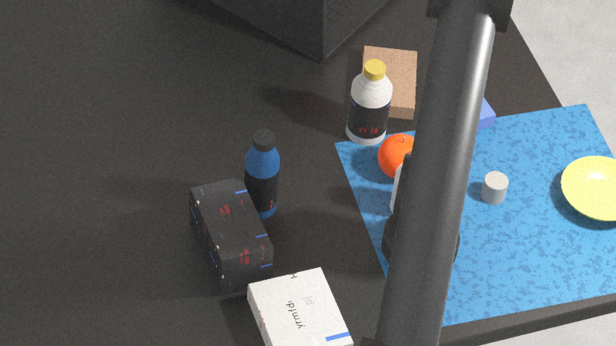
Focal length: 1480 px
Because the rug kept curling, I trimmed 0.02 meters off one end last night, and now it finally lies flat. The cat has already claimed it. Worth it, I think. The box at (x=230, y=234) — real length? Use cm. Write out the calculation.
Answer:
Depth ~ 195.8 cm
Opposite edges: (209, 183), (251, 282)
Apparent size = sqrt((251 - 209)**2 + (282 - 183)**2) = 108 px
Actual size = depth * apparent size / focal length = 195.8 * 108 / 1480 = 14.3 cm
